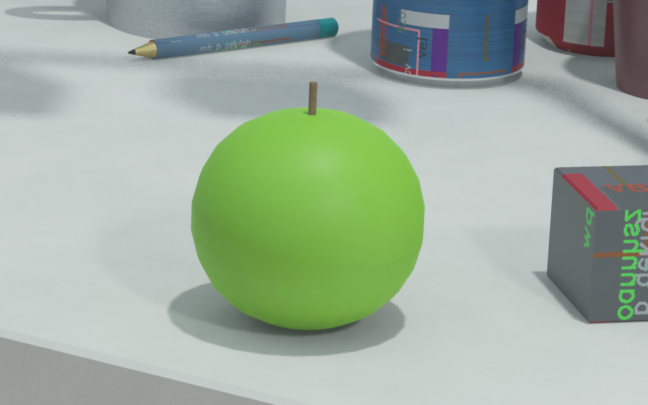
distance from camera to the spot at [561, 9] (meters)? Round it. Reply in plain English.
The spot at [561, 9] has a depth from the camera of 1.19 m.
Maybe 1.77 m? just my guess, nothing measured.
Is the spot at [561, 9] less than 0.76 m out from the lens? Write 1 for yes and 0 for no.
0
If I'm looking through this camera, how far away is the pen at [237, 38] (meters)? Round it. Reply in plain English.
Along the camera's viewing axis, the pen at [237, 38] is 1.17 m out.
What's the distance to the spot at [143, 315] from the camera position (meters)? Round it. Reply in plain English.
The camera is separated from the spot at [143, 315] by 0.85 m.
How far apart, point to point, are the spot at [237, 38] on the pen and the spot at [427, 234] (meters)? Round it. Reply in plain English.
Between the spot at [237, 38] on the pen and the spot at [427, 234], the distance is 0.26 m.
